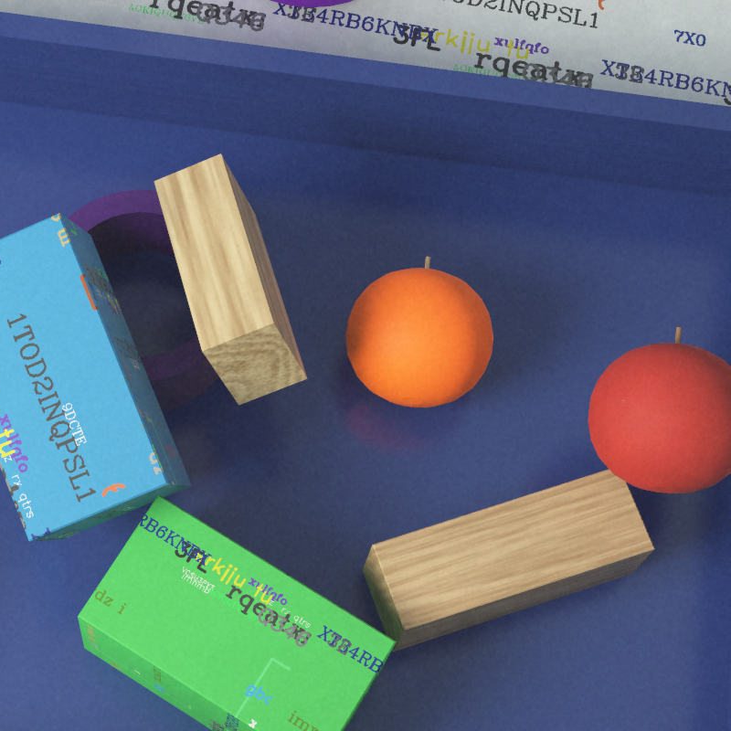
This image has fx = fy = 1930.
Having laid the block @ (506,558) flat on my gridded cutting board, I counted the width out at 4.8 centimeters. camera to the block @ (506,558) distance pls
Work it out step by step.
True size = 4.8 cm (your figure)
Edges: (491, 507), (524, 607)
Size in the image = sqrt((524 - 491)^2 + (607 - 507)^2) = 105 px
Distance = focal length * true size / size in the image = 1930 * 4.8 / 105 = 88.2 cm
